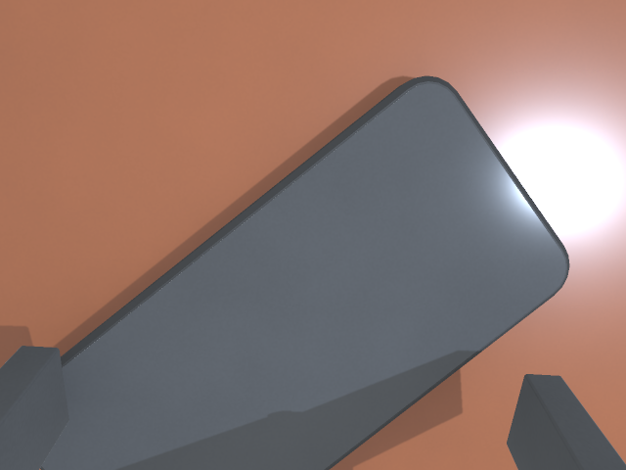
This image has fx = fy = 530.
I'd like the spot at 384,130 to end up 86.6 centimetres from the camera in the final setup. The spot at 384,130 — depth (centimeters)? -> 12.9 centimetres
